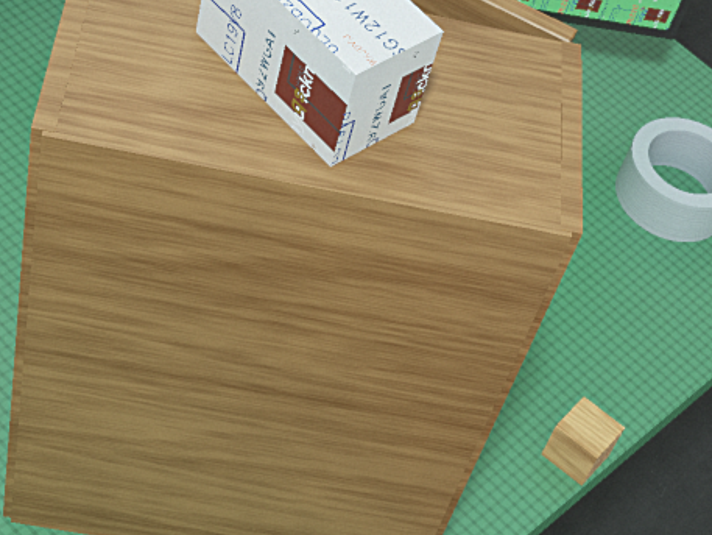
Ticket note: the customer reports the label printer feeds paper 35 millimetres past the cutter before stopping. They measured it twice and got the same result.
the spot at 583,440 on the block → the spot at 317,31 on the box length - 529 millimetres
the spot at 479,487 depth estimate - 1333 millimetres
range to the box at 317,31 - 910 millimetres
